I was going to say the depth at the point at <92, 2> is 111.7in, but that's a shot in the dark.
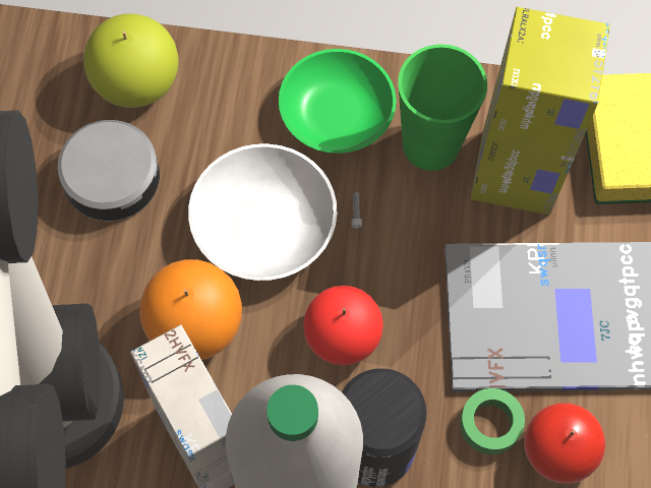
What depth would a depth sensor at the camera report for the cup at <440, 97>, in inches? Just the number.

44.8

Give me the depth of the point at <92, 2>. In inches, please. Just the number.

83.2

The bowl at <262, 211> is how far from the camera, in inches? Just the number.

44.8

